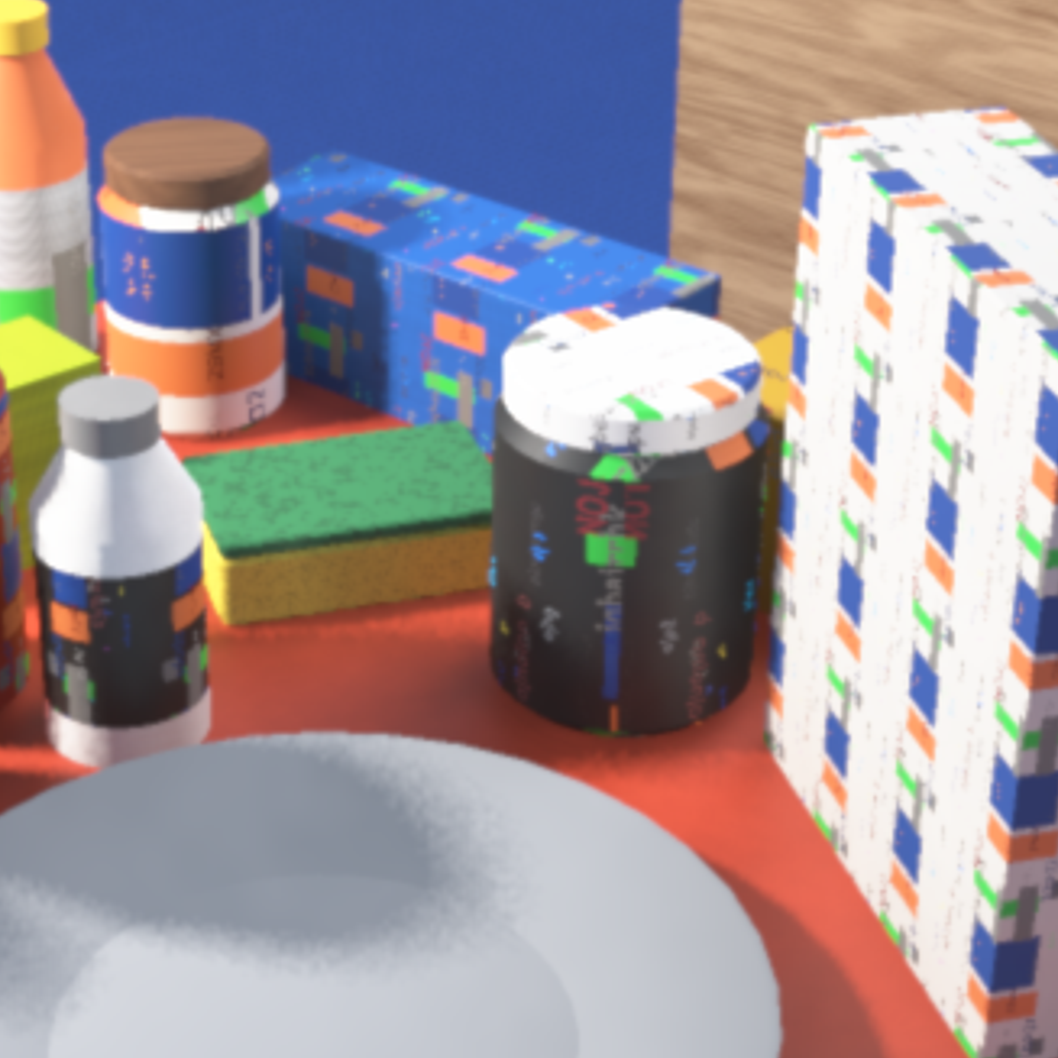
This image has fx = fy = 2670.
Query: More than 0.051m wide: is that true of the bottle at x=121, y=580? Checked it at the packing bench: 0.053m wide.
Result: yep
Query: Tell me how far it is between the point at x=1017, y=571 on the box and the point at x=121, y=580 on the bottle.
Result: about 0.297m
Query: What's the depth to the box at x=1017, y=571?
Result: about 0.69m
